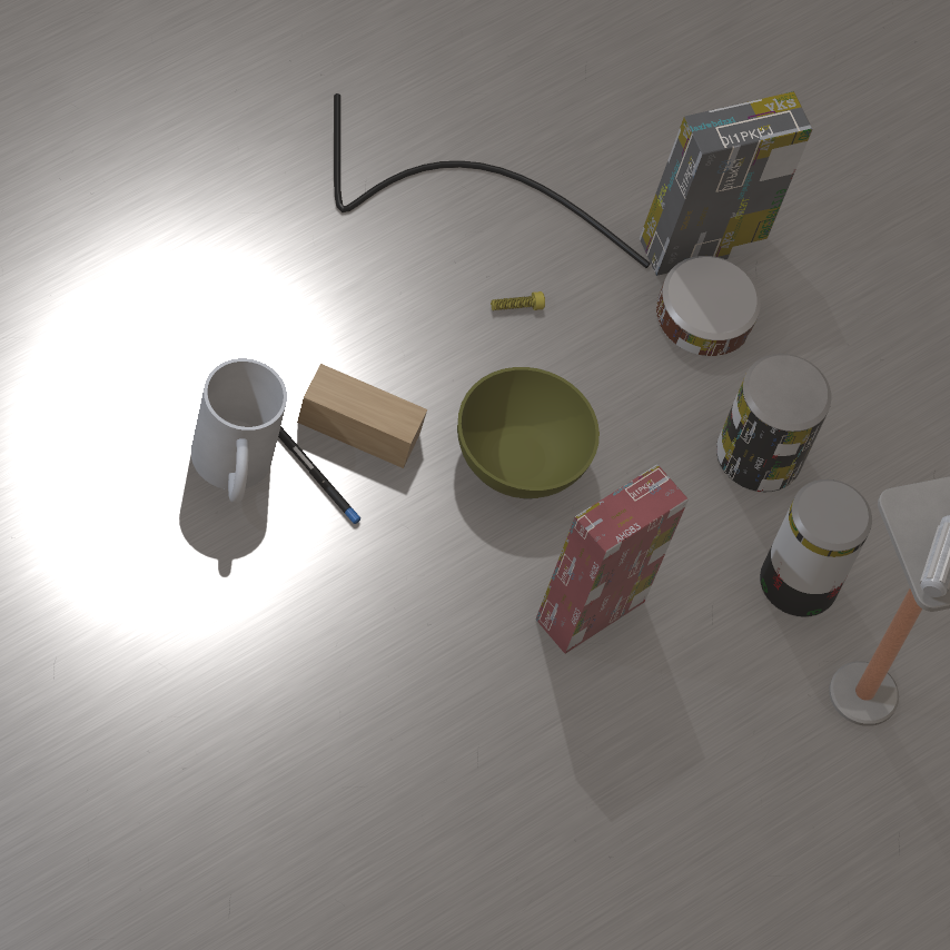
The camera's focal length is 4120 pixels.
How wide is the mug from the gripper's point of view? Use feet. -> 0.2
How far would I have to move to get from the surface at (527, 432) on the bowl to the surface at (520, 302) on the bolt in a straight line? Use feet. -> 0.4
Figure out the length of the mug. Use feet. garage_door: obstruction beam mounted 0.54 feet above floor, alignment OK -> 0.4
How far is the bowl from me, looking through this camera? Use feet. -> 11.3
